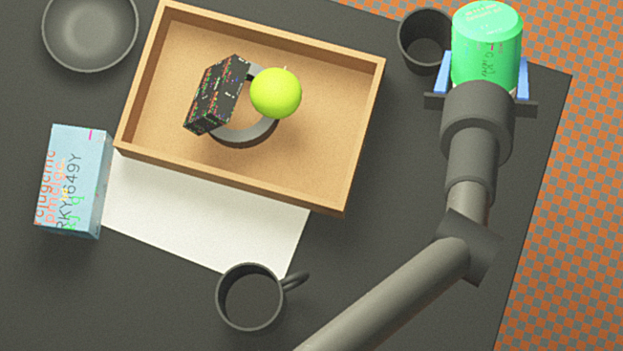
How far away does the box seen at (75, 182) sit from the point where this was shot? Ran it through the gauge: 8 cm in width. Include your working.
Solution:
Actual span ≈ 8.0 cm (given)
Edges: (43, 176), (107, 187)
Apparent span = √((107 − 43)² + (187 − 176)²) = 65 px
Focal length ≈ 1510 px
Distance from the camera = focal length × actual span ÷ apparent span = 1510 × 8.0 ÷ 65 = 185.8 cm
